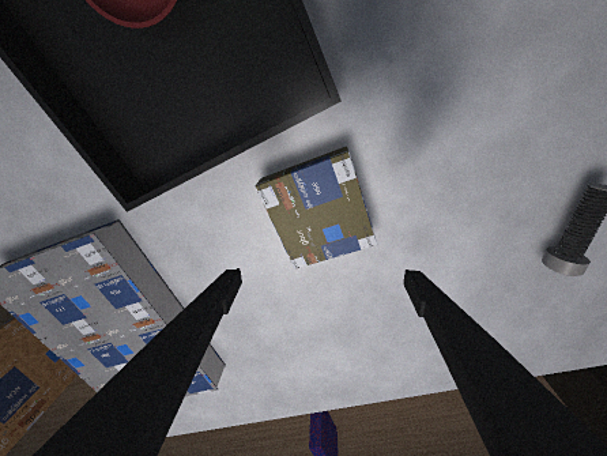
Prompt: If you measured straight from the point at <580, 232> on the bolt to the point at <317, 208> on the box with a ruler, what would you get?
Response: 22.8 centimetres.

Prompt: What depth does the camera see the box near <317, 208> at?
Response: 22.5 centimetres.

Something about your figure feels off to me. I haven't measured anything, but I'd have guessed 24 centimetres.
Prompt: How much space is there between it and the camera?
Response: 22.5 centimetres.

